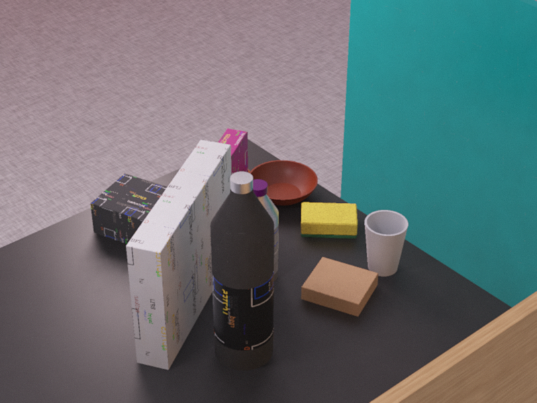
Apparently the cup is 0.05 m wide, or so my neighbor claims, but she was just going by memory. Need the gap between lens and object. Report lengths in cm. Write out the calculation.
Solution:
True size: about 5.9 cm
Endpoints: (366, 238), (402, 247)
Size in the image = sqrt((402 - 366)^2 + (247 - 238)^2) = 37 px
Focal length: about 1060 px
Depth = focal length * true size / size in the image = 1060 * 5.9 / 37 = 169.0 cm
